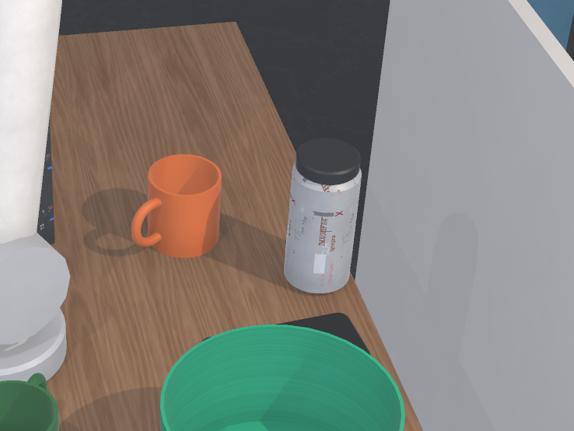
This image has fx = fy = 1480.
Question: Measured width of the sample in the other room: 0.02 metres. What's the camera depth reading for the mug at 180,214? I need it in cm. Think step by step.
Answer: Real span ~ 8.0 cm
Edge pixels: (144, 203), (219, 208)
Apparent span = sqrt((219 - 144)**2 + (208 - 203)**2) = 75 px
Distance = focal length * real span / apparent span = 1480 * 8.0 / 75 = 157.9 cm
